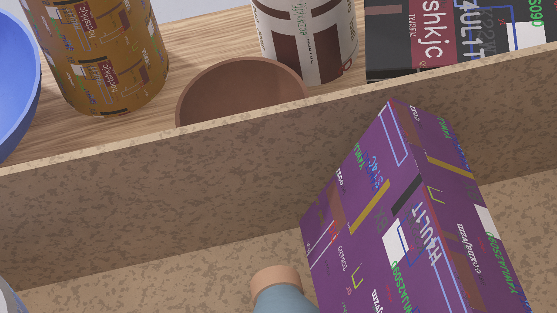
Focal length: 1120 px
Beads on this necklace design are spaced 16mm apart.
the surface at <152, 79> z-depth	762mm
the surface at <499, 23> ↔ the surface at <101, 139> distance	282mm
